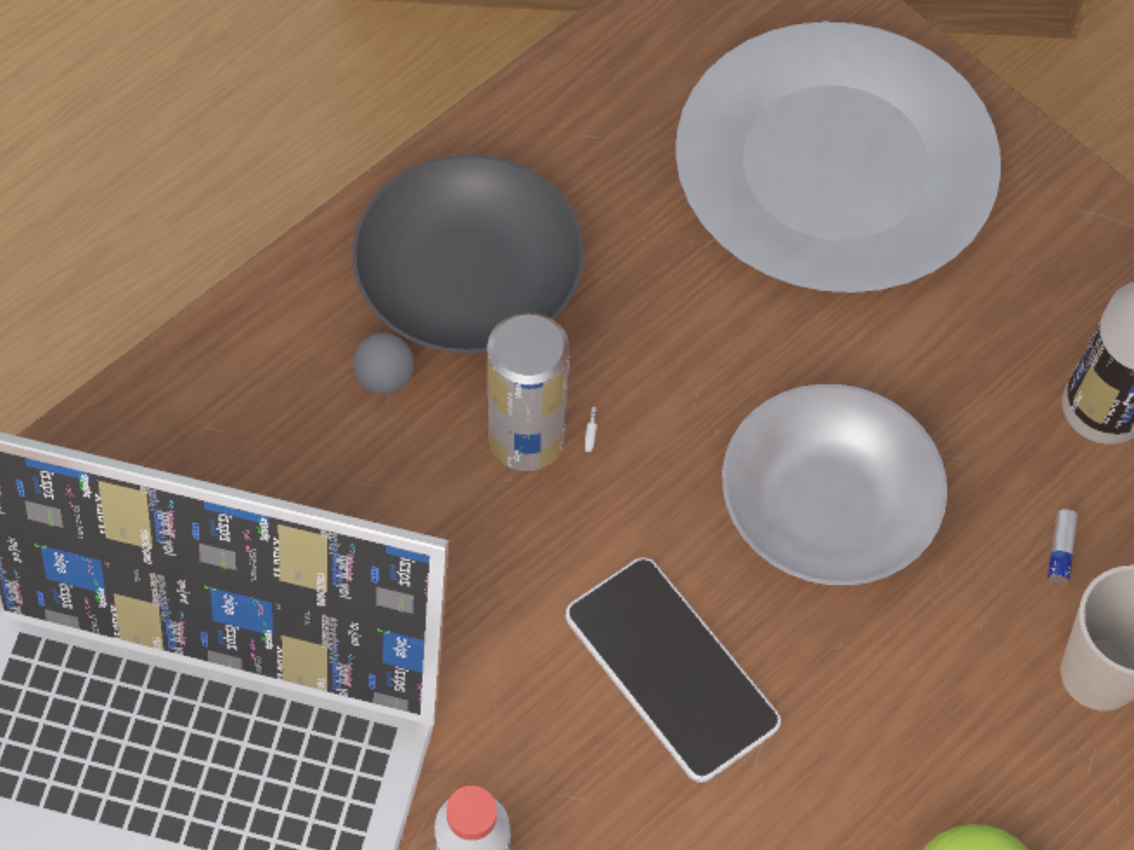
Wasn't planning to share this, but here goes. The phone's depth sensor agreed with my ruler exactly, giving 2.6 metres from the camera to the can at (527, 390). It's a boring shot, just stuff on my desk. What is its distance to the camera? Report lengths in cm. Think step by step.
Depth = 260.0 cm, as given
So the depth is 260.0 cm.
